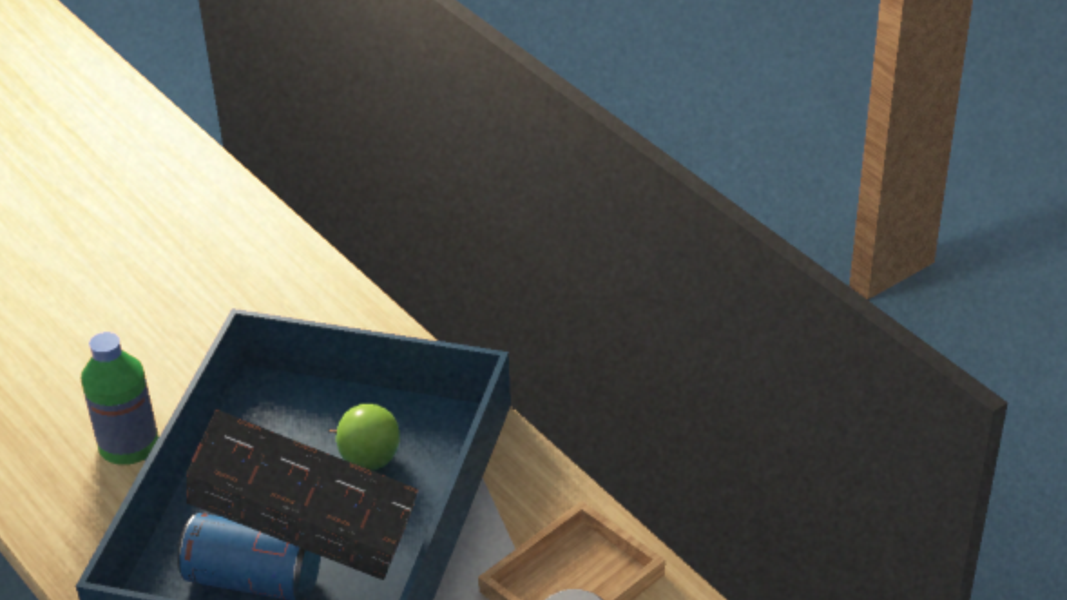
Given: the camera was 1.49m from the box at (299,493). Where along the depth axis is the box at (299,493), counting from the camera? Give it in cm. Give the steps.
Distance = 149.0 cm (your figure)
Answer: 149.0 cm
